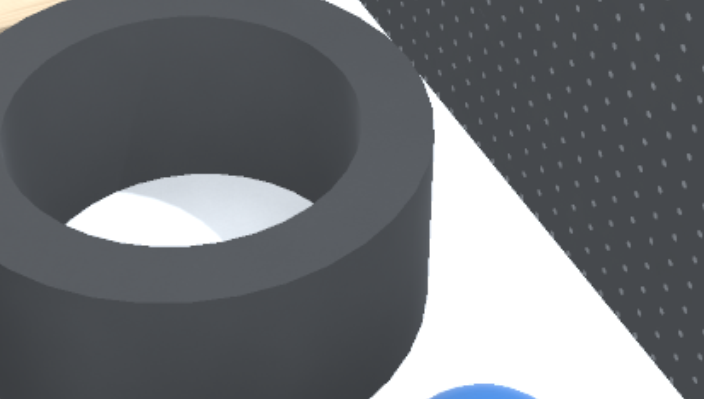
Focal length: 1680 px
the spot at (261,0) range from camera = 39 centimetres.
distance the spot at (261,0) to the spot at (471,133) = 77.4 centimetres.
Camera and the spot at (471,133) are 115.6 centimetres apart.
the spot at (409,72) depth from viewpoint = 37 centimetres.
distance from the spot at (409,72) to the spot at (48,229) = 8.8 centimetres.
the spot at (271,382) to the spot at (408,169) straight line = 5.2 centimetres.
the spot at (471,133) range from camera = 115.6 centimetres.
